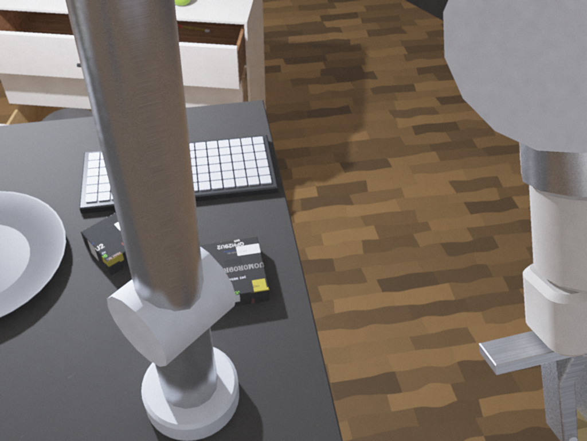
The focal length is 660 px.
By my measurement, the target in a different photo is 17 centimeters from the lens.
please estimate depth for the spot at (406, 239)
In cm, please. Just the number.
219.4

